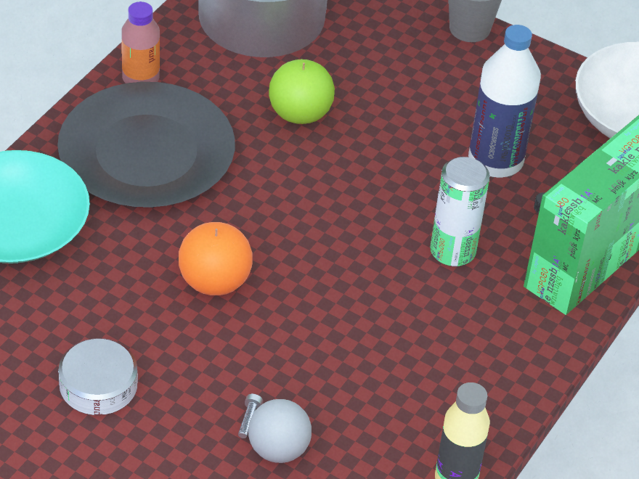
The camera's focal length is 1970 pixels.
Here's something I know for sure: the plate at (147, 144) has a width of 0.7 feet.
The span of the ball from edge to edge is 0.2 feet.
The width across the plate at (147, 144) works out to 0.7 feet.
